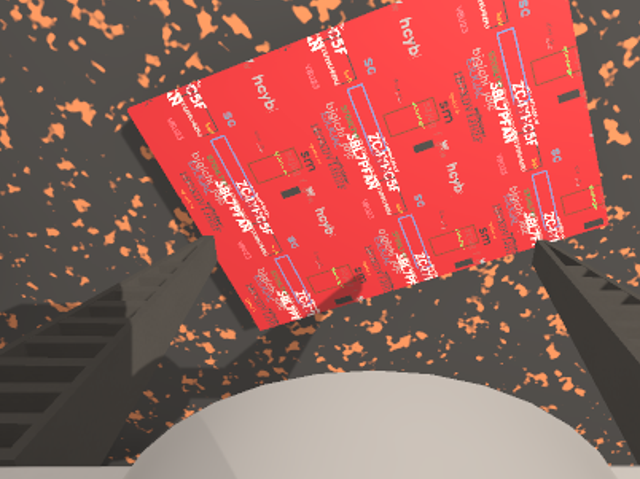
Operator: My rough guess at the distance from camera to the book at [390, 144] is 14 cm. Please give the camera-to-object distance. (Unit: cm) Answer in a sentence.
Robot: It's about 17.9 cm away.
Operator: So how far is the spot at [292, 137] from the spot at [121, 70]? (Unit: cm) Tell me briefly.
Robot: About 8.4 cm apart.
